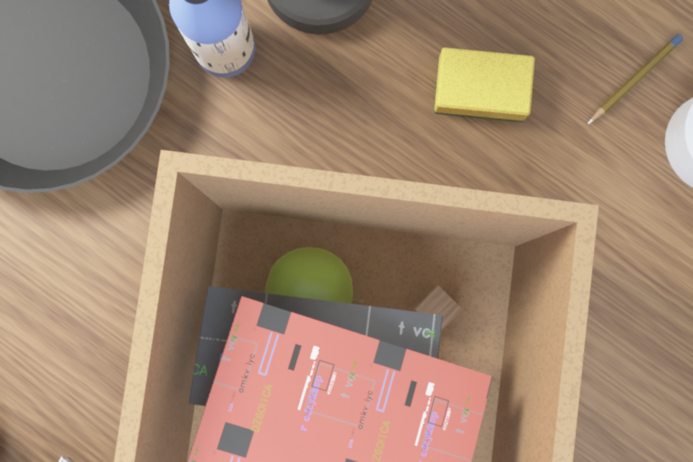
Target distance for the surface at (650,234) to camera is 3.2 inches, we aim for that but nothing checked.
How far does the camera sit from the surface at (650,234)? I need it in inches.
31.7

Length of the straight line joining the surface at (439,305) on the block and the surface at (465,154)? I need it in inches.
5.9

